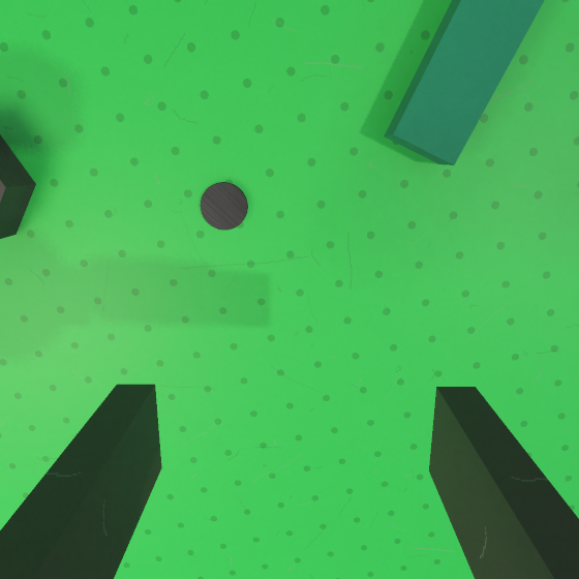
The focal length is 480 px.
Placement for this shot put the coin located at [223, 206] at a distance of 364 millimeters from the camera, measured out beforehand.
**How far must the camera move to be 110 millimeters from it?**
Going by the figure you gave, it's 254 millimeters.

